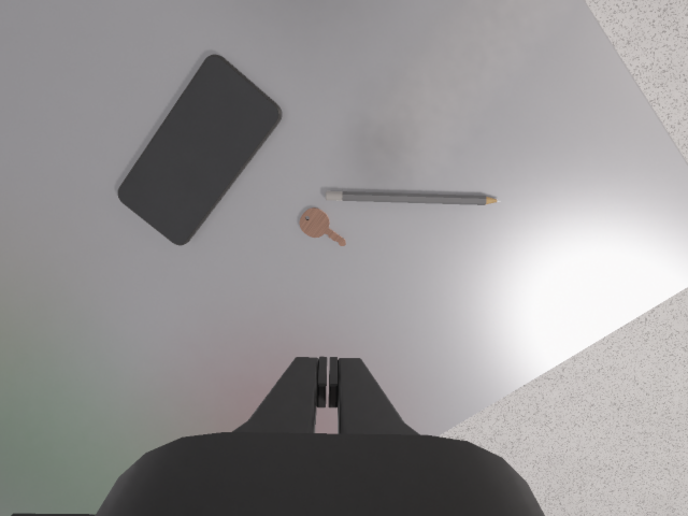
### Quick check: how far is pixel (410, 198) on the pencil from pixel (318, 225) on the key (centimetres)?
8.3 cm

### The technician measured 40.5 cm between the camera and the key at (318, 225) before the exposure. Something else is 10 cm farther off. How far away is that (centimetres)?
50.5 cm

